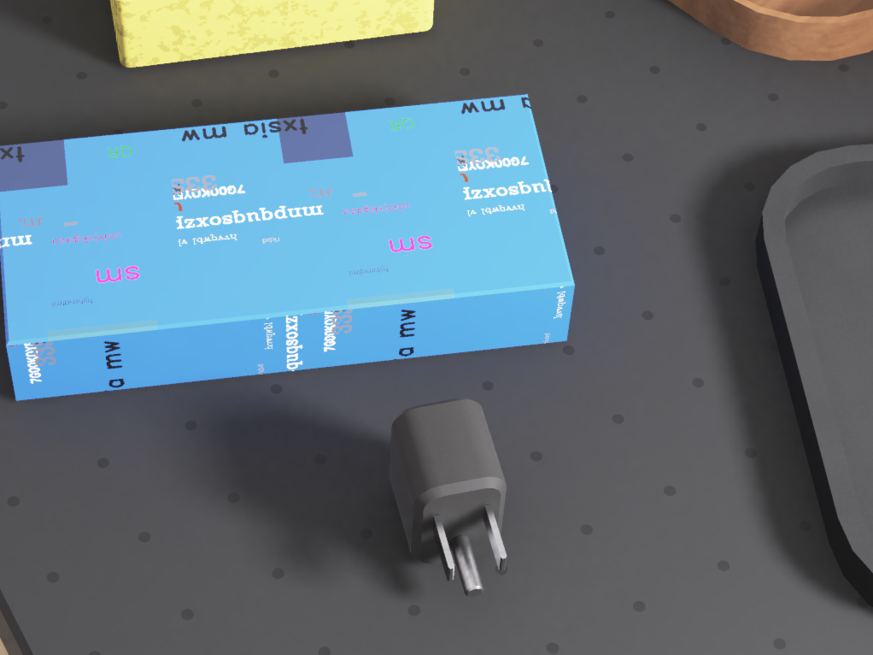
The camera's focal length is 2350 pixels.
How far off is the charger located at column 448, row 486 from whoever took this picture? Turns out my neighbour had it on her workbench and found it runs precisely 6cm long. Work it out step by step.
Real size: about 6.0 cm (as stated)
Endpoints: (425, 403), (479, 593)
Size in pixels = sqrt((479 - 425)^2 + (593 - 403)^2) = 198 px
Distance from the camera = focal length * real size / size in pixels = 2350 * 6.0 / 198 = 71.2 cm
